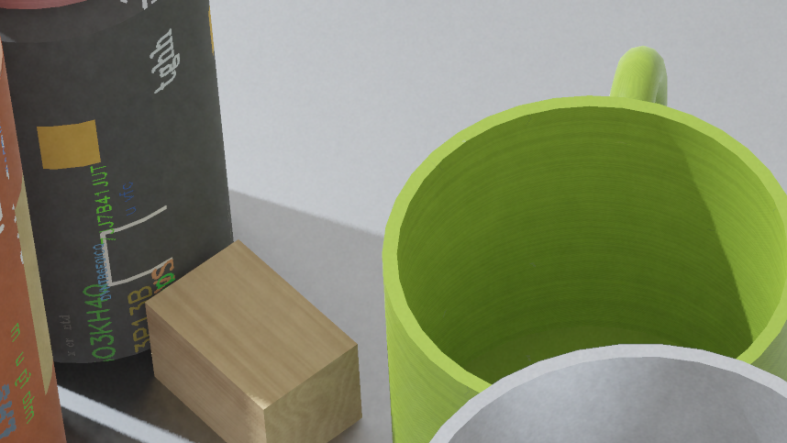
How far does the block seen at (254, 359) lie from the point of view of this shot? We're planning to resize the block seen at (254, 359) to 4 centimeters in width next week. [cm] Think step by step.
True size ~ 4.9 cm
Opposite edges: (172, 283), (337, 434)
Apparent size = sqrt((337 - 172)**2 + (434 - 283)**2) = 224 px
Focal length ~ 3990 px
Depth = focal length * true size / apparent size = 3990 * 4.9 / 224 = 87.3 cm
